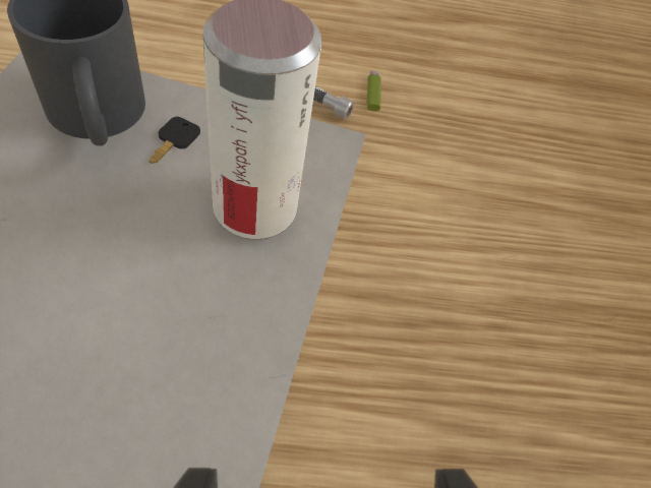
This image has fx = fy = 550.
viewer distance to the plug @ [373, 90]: 42.6 cm
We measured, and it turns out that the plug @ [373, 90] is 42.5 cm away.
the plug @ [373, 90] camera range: 42.5 cm
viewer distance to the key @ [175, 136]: 37.6 cm
